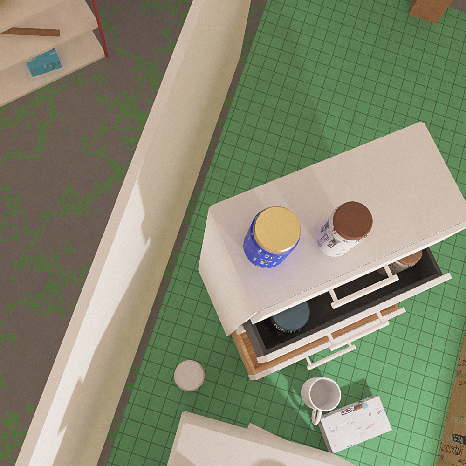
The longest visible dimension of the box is 7 in.
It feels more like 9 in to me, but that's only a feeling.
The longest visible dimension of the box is 7 in.
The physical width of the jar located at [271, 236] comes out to 3 in.
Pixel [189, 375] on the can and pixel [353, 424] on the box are 17 in apart.
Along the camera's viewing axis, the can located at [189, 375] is 58 in out.
